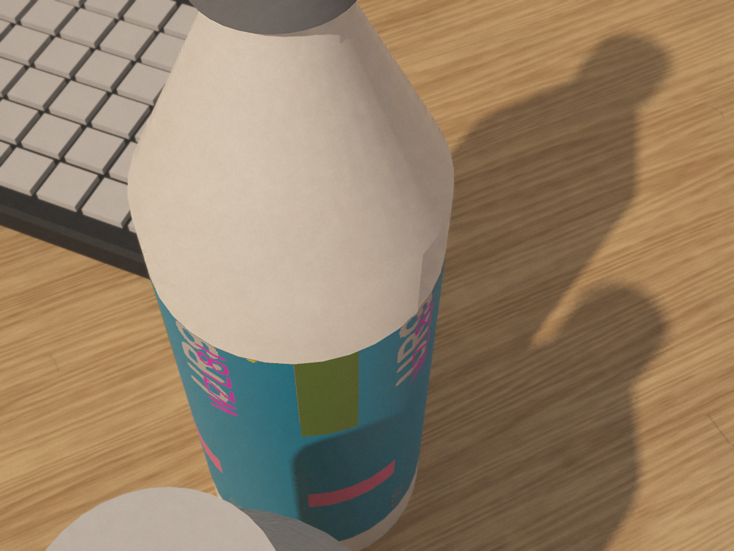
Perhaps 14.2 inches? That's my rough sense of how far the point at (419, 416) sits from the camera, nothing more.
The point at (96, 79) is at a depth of 15.3 inches.
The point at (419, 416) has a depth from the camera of 10.2 inches.
